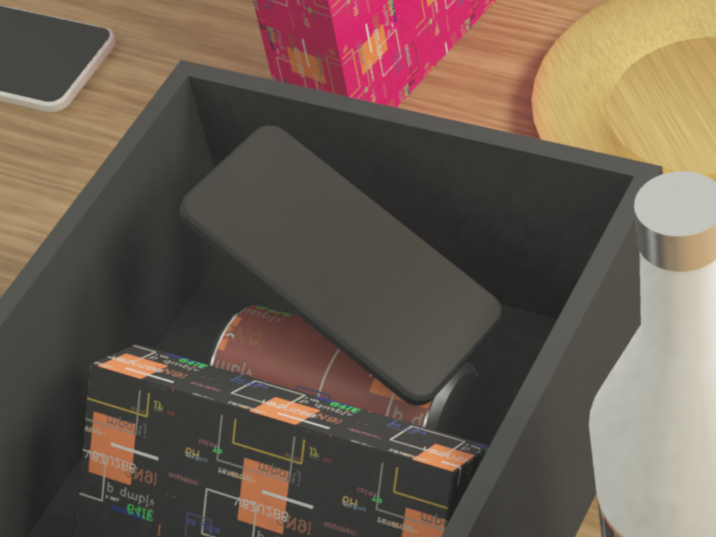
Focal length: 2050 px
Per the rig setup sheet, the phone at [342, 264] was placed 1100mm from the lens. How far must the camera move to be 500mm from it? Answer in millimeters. 600mm
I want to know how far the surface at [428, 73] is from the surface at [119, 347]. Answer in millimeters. 312mm
